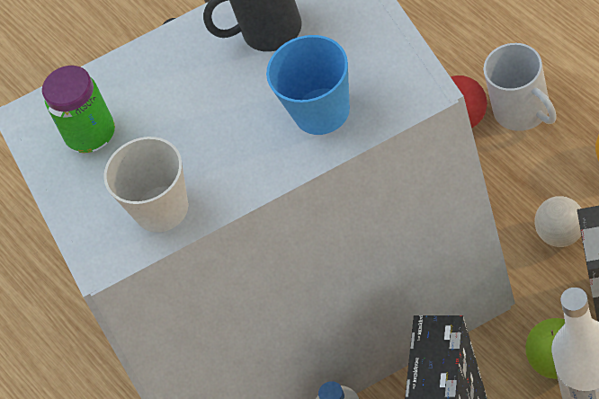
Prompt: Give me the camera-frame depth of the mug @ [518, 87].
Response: Around 2.94 meters.

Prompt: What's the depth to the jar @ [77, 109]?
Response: Around 2.34 meters.

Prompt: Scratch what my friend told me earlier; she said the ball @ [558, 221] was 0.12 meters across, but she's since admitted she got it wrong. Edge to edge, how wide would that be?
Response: Around 0.06 meters.

